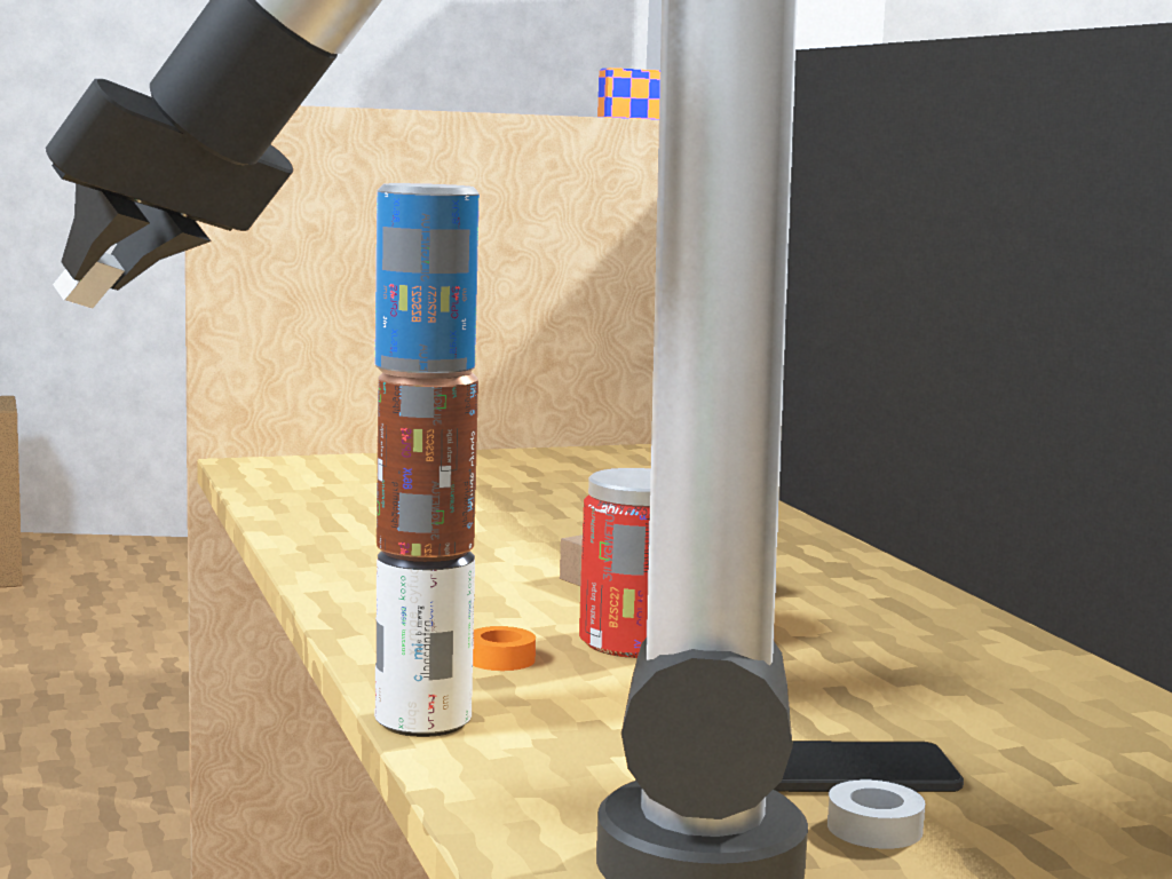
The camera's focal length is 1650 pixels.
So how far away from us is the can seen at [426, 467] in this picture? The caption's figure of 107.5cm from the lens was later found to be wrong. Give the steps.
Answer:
Physical span ≈ 6.5 cm
Edge pixels: (377, 466), (475, 467)
Span in pixels = √((475 − 377)² + (467 − 466)²) = 98 px
Depth = focal length × physical span ÷ span in pixels = 1650 × 6.5 ÷ 98 = 109.4 cm
